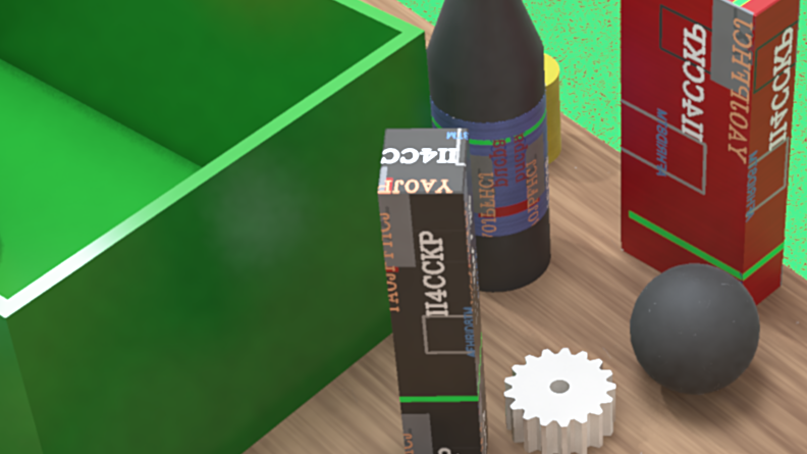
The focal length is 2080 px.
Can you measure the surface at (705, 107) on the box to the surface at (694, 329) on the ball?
About 112 mm.
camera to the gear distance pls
About 1034 mm.
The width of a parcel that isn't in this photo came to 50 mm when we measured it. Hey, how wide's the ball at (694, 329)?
About 65 mm.
